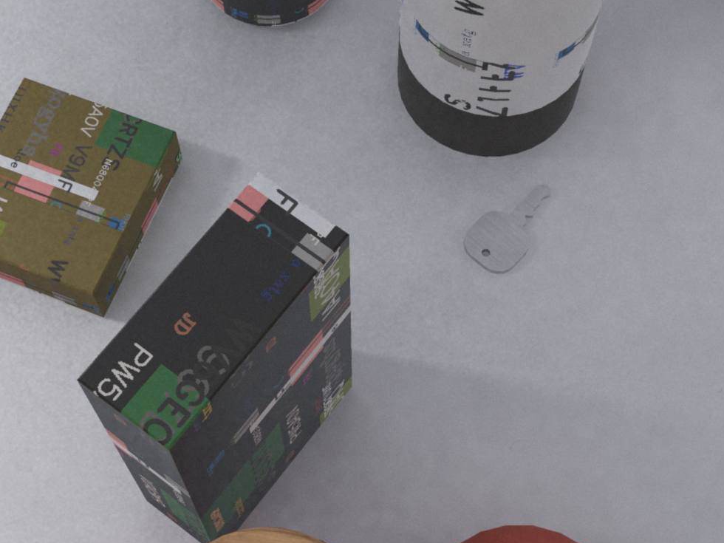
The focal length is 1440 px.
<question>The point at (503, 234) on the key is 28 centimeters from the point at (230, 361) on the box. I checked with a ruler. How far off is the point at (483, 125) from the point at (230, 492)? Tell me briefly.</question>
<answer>I get 25.5 centimeters.</answer>
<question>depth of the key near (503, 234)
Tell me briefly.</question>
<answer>81.5 centimeters.</answer>
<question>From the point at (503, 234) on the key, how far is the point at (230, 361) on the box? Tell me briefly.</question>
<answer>I get 28 centimeters.</answer>
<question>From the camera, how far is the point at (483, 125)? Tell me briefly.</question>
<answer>80.4 centimeters from the camera.</answer>
